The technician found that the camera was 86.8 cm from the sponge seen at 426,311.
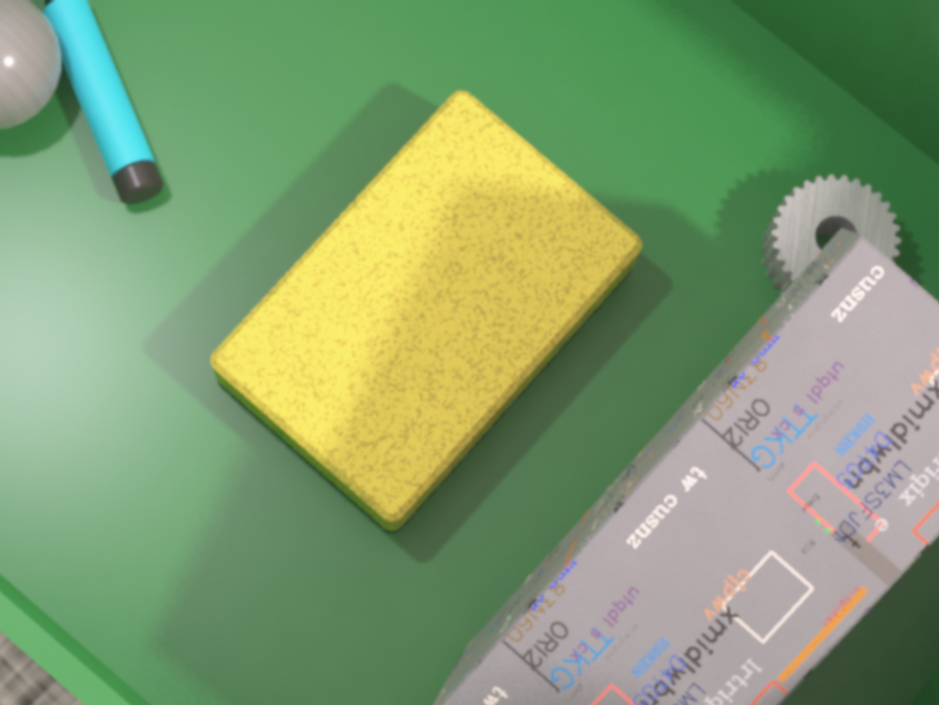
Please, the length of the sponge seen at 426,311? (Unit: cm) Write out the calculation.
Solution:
Depth = 86.8 cm (your figure)
Edge pixels: (296, 453), (553, 165)
Size in the image = √((553 - 296)² + (453 - 165)²) = 386 px
Focal length ≈ 2230 px
Real size = depth · size in the image / focal length = 86.8 · 386 / 2230 = 15.0 cm
